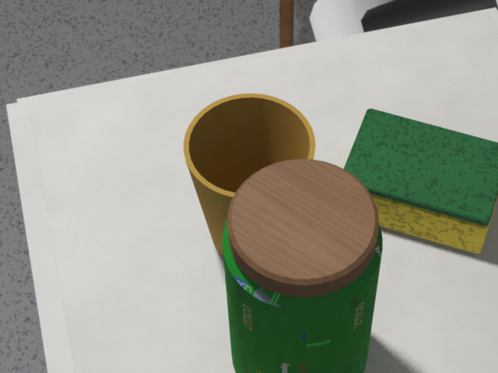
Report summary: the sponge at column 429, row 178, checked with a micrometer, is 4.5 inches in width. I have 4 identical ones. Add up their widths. 18 inches
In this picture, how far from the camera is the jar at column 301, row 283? About 25.1 inches
